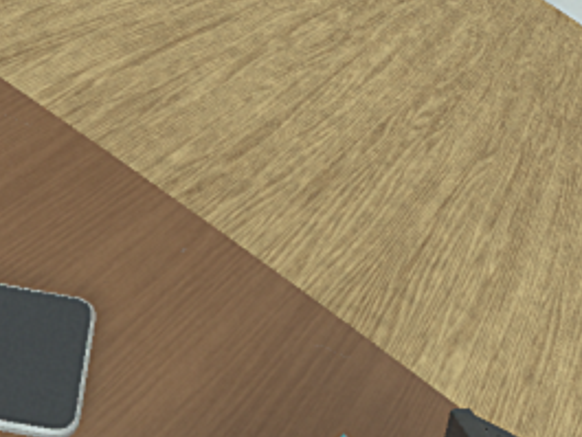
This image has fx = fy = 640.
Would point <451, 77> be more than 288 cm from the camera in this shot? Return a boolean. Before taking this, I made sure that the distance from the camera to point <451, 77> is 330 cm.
true
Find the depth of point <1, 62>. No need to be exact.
That's 220 cm.
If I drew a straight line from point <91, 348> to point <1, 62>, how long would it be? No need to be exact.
I get 219 cm.
